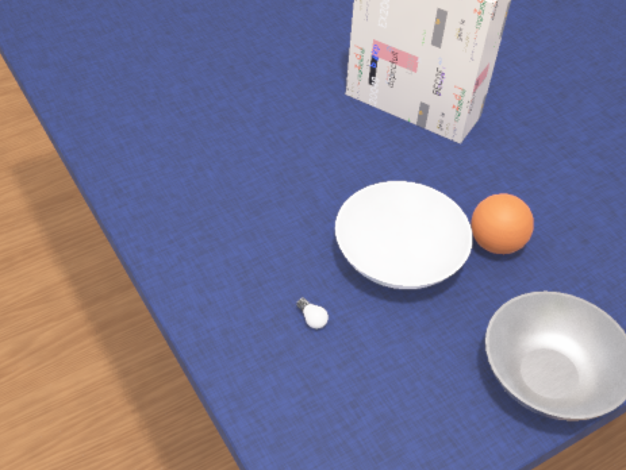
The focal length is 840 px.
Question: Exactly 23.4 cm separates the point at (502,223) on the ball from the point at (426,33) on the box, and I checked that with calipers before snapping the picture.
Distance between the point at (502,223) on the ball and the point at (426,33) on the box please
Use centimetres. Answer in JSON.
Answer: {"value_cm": 23.4}

